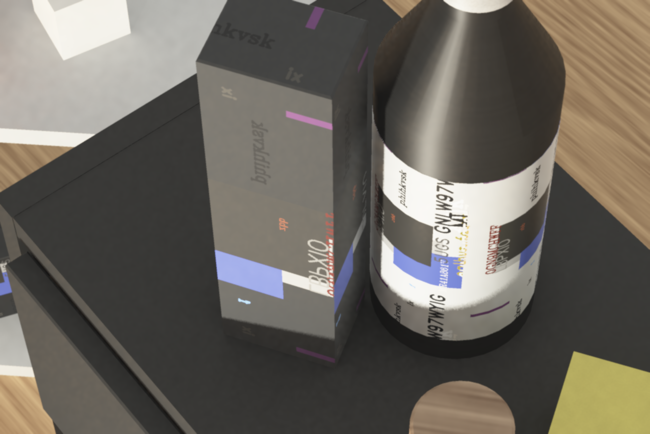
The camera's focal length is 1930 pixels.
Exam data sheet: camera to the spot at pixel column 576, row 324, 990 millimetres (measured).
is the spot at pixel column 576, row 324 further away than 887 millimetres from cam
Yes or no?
Yes.
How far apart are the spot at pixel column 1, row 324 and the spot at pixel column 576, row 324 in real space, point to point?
964 millimetres.
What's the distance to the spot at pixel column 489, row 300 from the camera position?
937 millimetres.
